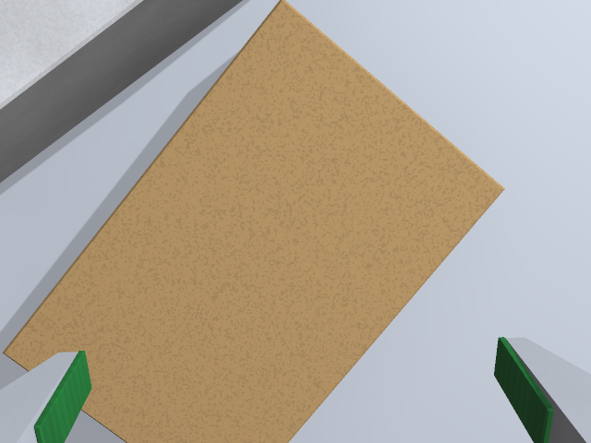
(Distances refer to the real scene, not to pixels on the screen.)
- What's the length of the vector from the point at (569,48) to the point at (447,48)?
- Around 4.5 centimeters.
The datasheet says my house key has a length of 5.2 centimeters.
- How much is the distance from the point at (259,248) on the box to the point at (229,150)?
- Somewhere around 3.3 centimeters.
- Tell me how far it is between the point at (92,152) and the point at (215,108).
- ~5.6 centimeters
